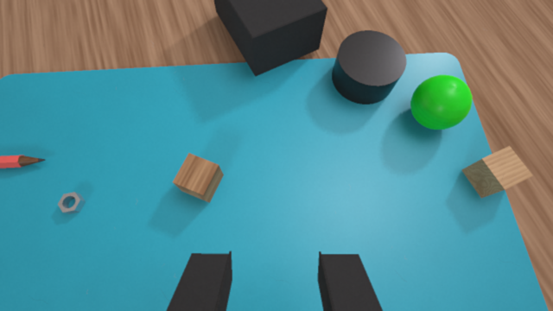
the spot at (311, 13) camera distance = 219 millimeters.
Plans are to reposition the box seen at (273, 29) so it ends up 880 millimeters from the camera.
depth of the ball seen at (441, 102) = 204 millimeters.
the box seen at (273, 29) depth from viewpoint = 213 millimeters.
